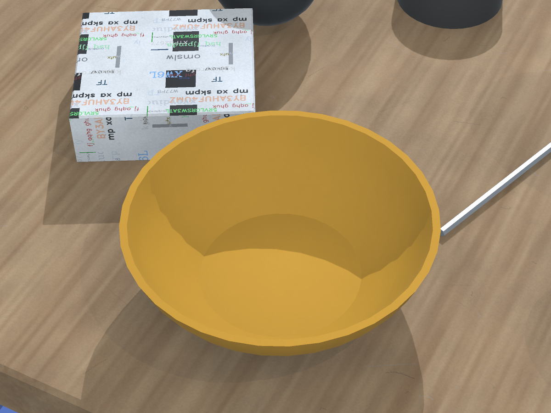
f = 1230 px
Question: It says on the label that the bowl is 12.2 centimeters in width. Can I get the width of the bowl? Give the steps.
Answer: Physical size ≈ 12.2 cm, as given
Answer: 12.2 cm
